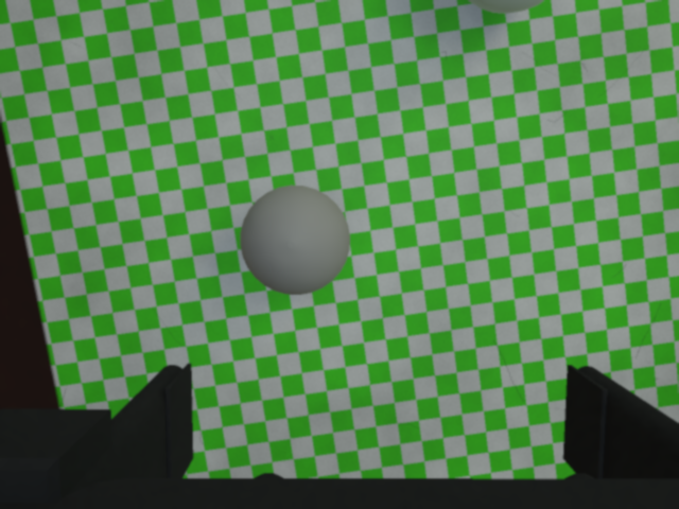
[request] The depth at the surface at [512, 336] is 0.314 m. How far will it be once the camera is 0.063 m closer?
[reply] That would be 0.251 m.
